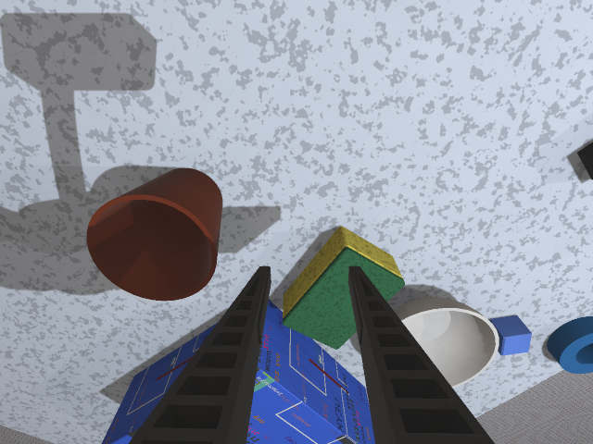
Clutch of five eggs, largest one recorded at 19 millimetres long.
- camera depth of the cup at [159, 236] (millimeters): 247
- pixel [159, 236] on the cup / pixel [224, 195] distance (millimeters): 58
